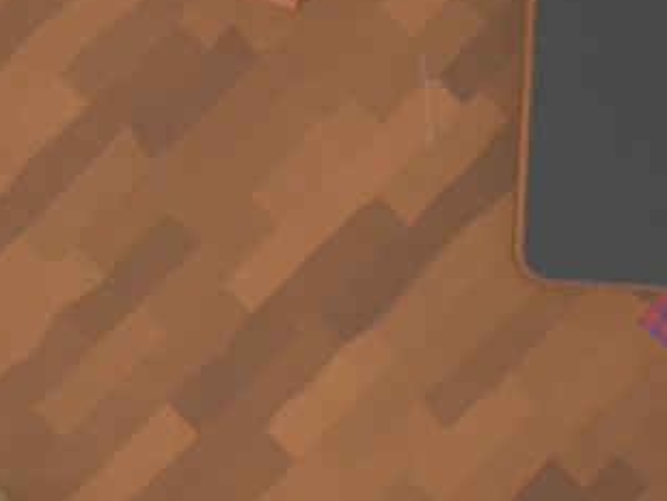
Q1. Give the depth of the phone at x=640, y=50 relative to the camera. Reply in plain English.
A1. It's roughly 45.1 cm from the lens.

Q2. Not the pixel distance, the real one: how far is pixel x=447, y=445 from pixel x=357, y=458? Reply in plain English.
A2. Looks like 3 cm.

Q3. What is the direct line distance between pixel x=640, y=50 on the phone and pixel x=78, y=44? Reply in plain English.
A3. Close to 18.4 cm.

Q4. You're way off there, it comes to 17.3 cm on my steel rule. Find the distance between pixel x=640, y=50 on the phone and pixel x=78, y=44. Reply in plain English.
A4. 17.3 cm

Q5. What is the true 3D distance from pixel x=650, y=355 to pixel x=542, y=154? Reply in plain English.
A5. Straight line: 7.1 cm.

